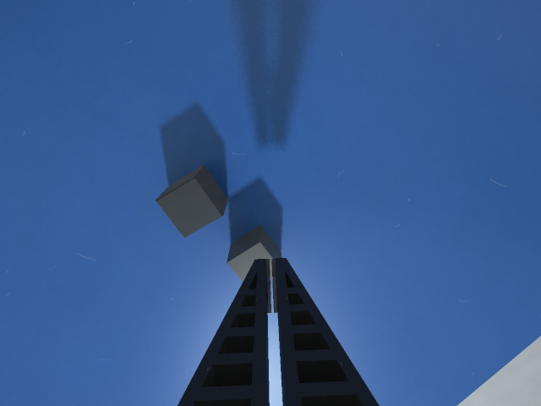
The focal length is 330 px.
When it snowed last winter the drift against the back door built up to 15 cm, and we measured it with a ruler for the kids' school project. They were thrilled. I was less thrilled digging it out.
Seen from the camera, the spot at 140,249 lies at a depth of 19 cm.
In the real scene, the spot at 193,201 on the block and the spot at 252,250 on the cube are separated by 4 cm, point to point.
